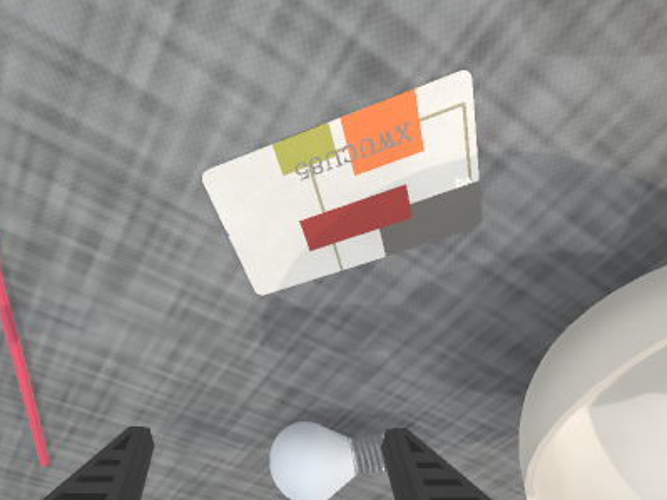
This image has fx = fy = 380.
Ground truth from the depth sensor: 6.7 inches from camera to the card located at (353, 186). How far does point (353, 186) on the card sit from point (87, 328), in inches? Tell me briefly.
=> It comes to 6 inches.
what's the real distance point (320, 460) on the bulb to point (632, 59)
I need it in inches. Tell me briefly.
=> I get 8.8 inches.
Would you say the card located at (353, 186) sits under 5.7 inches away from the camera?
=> No.
